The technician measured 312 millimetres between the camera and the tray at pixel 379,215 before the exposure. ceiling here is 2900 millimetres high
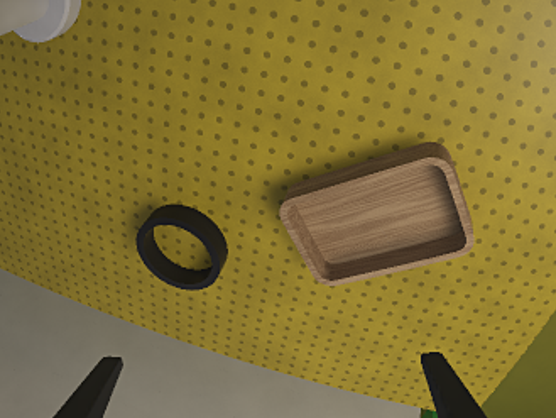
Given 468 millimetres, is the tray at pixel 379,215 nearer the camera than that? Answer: yep
